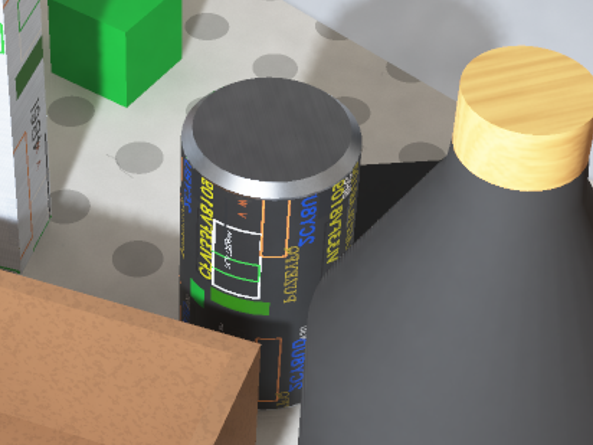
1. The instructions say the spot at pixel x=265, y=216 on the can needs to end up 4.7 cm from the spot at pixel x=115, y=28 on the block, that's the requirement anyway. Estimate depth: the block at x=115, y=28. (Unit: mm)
833 millimeters.
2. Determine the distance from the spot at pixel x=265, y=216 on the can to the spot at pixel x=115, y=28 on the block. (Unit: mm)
209 millimeters.
